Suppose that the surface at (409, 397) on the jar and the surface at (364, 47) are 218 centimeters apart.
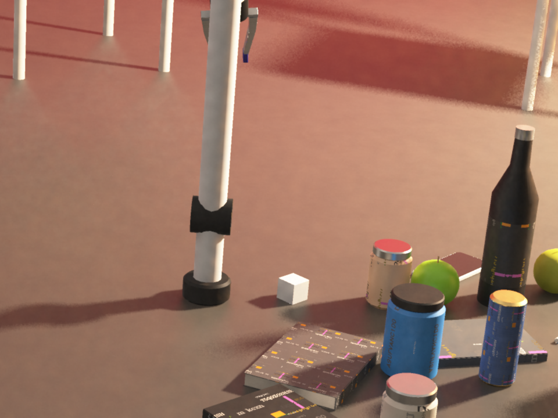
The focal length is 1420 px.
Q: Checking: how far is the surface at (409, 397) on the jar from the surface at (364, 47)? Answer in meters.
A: 2.18 metres
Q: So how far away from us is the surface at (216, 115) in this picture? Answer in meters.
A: 1.93 metres
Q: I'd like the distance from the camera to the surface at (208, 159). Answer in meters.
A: 1.96 metres
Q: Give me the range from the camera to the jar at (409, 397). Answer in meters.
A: 1.54 metres
